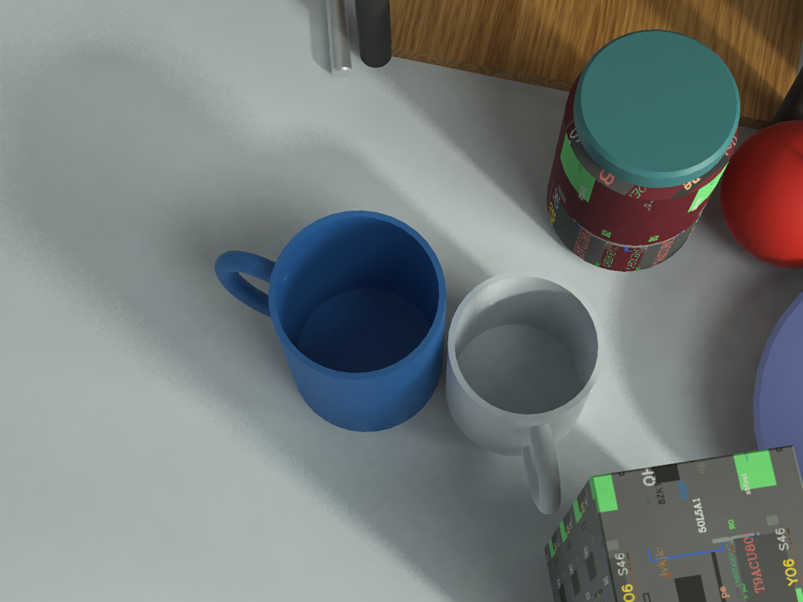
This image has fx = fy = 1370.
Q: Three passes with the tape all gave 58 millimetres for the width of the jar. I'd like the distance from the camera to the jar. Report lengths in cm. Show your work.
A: Real size = 5.8 cm, as given
Opposite edges: (564, 112), (714, 187)
Size in the image = sqrt((714 - 564)**2 + (187 - 112)**2) = 168 px
Depth = focal length * real size / size in the image = 1370 * 5.8 / 168 = 47.3 cm
